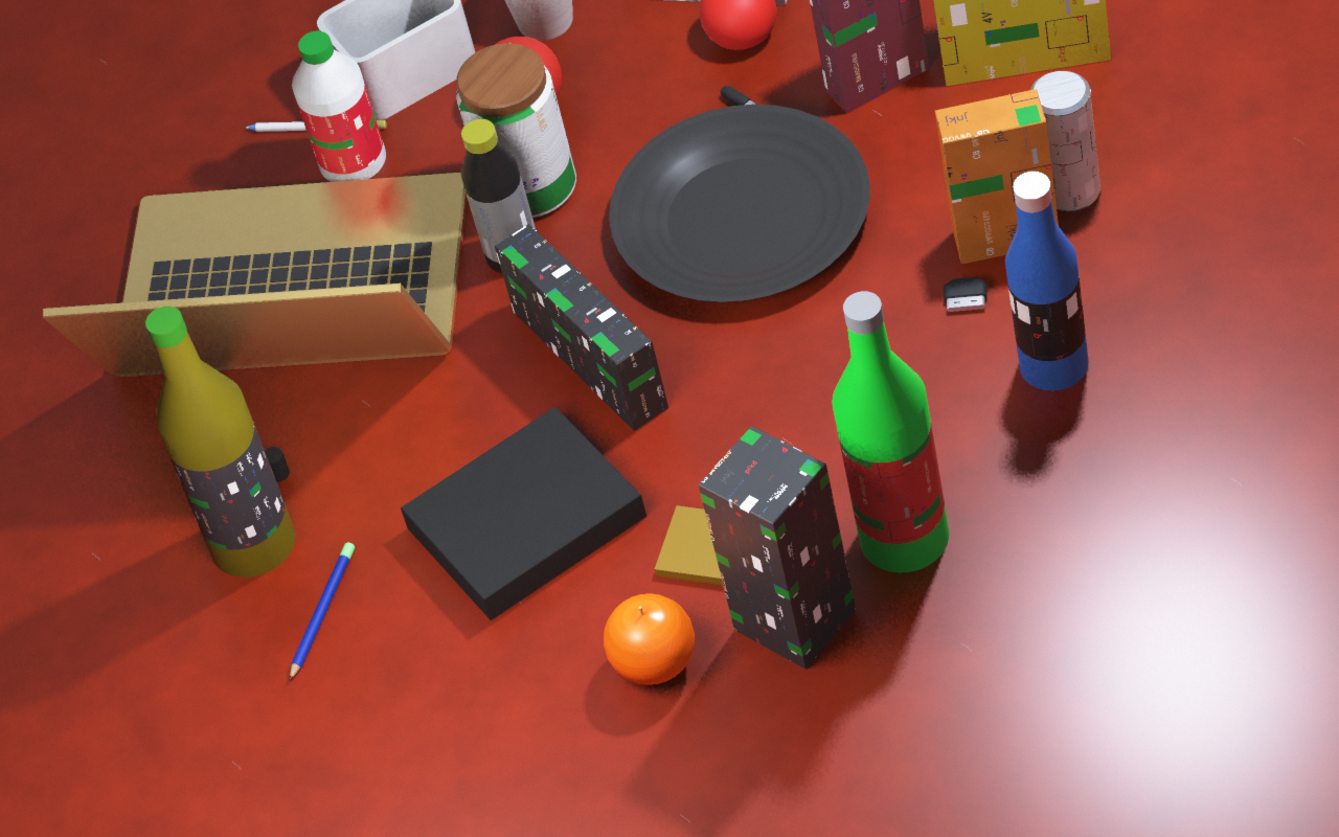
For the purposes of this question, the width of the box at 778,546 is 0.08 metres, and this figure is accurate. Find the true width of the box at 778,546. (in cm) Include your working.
Physical size = 8.0 cm (as stated)
No estimate is needed, so the answer is 8.0 cm.
